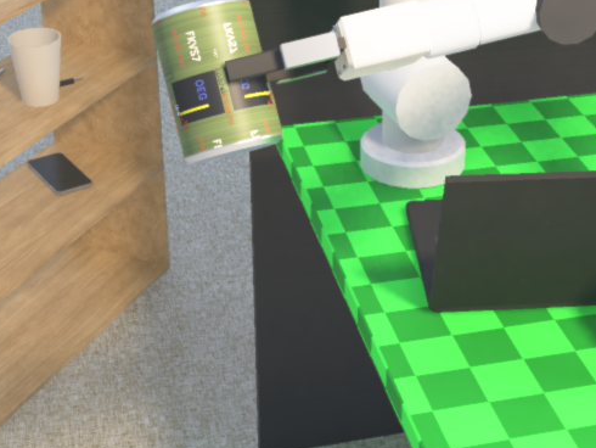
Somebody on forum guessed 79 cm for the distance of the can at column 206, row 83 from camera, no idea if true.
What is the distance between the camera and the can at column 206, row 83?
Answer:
The depth at the can at column 206, row 83 is 95.9 cm.
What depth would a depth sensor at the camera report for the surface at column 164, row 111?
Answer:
In camera coordinates, the surface at column 164, row 111 has a depth of 318.9 cm.
